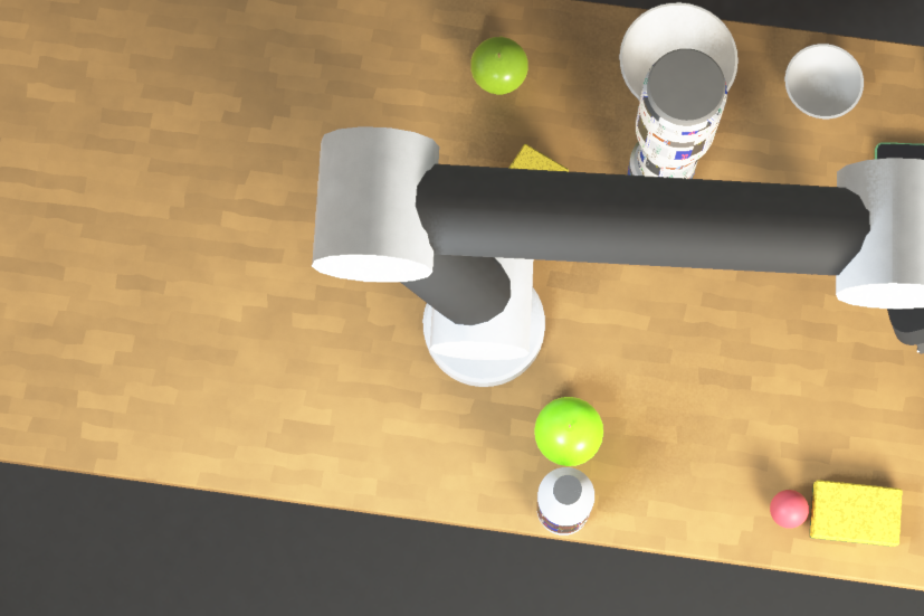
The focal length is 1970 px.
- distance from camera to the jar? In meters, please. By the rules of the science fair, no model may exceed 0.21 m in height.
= 1.94
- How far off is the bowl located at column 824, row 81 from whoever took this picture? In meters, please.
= 2.34
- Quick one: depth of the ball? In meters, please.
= 2.18
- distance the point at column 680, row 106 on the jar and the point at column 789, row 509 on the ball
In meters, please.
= 0.51
